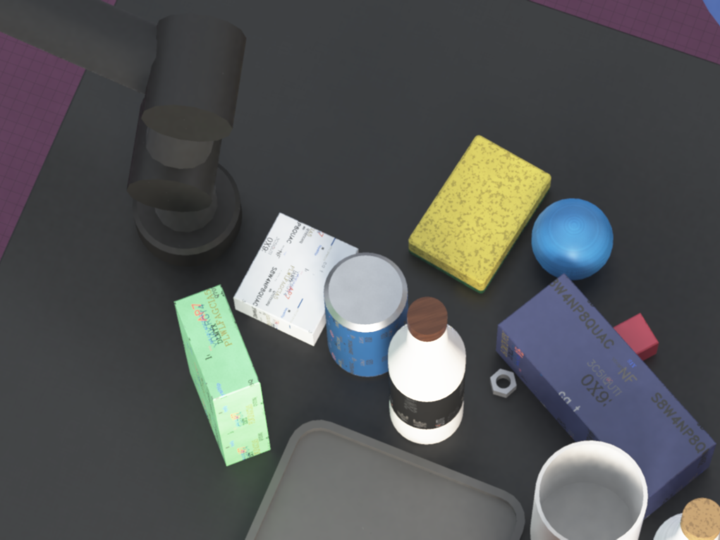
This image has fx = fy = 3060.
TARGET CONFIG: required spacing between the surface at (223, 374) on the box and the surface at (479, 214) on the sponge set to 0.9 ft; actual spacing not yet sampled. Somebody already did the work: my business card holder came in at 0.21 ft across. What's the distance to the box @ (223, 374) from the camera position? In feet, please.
7.6 ft
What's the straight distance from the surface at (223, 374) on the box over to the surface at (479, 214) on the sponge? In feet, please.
1 ft
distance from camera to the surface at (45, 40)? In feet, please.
7.6 ft
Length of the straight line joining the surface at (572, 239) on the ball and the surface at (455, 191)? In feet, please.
0.4 ft
